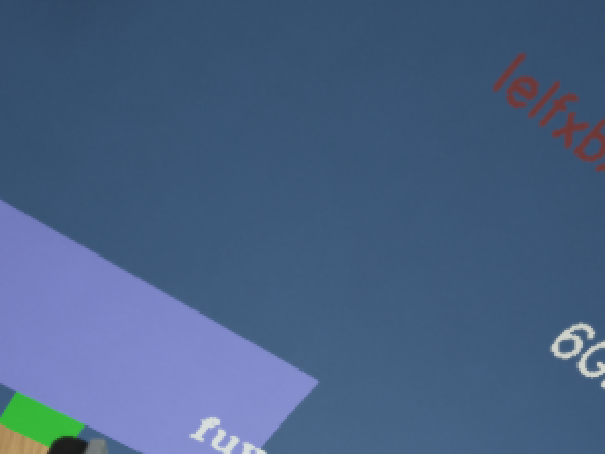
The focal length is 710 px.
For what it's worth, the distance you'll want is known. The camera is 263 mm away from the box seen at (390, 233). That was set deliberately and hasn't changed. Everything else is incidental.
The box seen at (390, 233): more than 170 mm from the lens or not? Yes.
